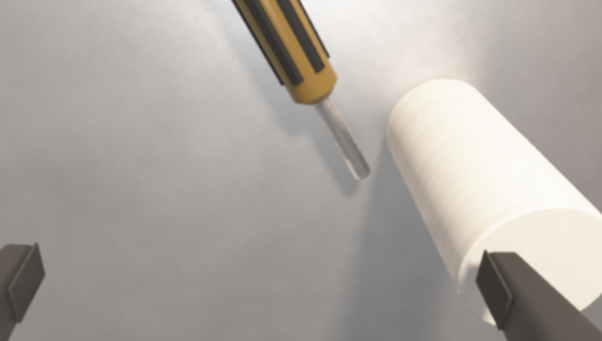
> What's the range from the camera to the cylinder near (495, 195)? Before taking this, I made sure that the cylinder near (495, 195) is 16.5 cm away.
16.5 cm
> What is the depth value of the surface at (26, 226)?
26.3 cm
